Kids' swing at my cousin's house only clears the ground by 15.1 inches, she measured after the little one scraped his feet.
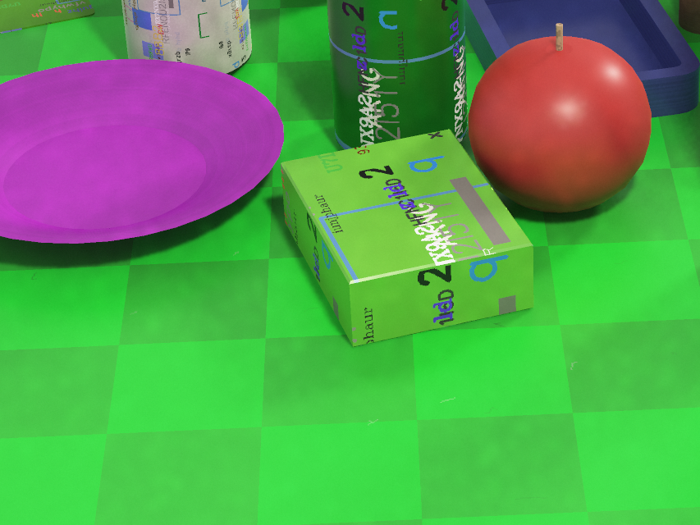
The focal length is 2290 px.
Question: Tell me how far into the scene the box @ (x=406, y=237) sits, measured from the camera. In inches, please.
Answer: 31.7 inches

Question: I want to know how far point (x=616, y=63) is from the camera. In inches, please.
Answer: 33.1 inches

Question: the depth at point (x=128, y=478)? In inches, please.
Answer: 29.2 inches

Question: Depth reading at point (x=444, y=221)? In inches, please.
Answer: 32 inches

